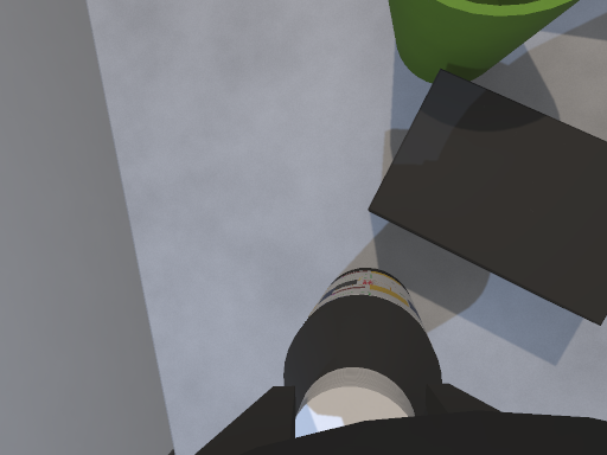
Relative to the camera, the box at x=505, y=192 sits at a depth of 17 centimeters.
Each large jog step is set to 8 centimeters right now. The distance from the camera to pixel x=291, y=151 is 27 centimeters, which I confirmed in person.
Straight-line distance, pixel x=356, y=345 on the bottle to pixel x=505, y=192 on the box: 10 centimeters.
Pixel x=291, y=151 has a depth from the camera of 27 centimeters.
